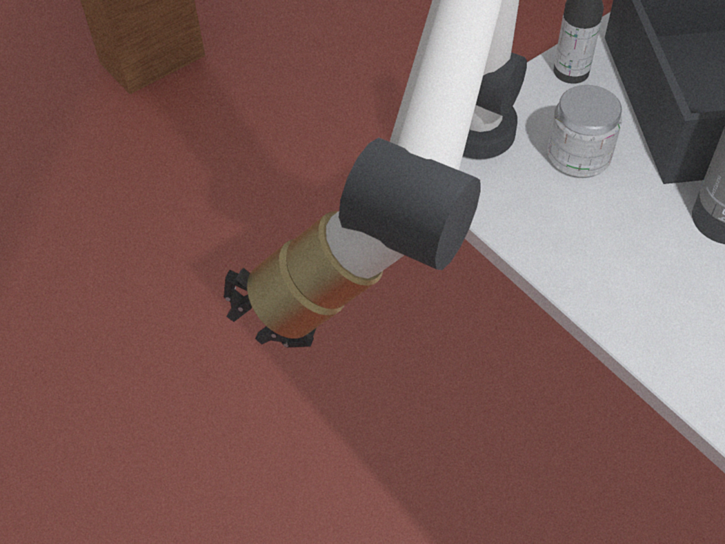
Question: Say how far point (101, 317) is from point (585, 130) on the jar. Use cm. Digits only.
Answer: 133.7

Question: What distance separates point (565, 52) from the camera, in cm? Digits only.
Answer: 138

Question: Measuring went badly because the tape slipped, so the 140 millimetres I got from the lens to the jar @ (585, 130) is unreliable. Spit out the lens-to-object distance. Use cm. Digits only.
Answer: 124.1

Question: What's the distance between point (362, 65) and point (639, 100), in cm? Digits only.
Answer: 142.4

